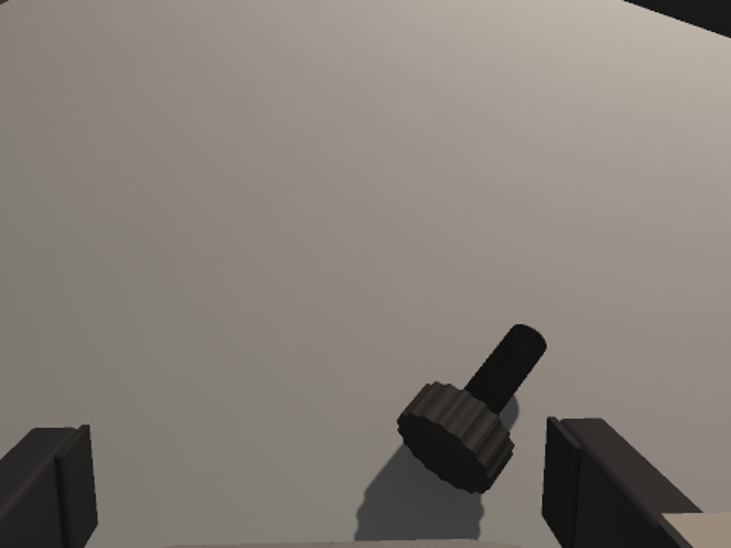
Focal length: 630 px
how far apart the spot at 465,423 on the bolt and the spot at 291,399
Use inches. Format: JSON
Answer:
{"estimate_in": 2.9}
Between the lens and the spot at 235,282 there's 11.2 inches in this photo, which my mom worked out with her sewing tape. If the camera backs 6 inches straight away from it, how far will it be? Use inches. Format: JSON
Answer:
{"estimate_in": 17.2}
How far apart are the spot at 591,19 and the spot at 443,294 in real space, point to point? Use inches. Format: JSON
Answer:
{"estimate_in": 10.5}
